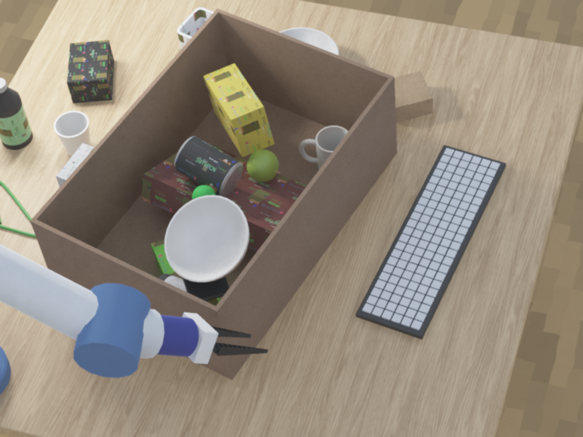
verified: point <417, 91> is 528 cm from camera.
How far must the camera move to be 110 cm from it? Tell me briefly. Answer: That would be 418 cm.
